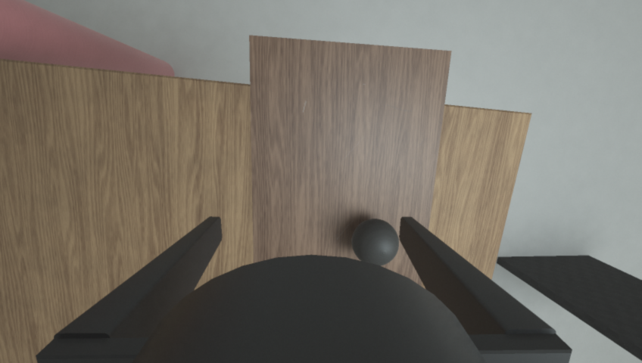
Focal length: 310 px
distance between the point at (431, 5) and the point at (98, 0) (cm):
115
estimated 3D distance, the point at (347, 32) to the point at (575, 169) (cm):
131
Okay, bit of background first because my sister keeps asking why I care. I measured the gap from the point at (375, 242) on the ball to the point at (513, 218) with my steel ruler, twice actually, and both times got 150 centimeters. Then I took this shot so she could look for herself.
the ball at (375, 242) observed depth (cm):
35
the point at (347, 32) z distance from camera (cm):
117
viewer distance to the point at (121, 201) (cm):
33
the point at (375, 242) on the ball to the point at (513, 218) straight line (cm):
150
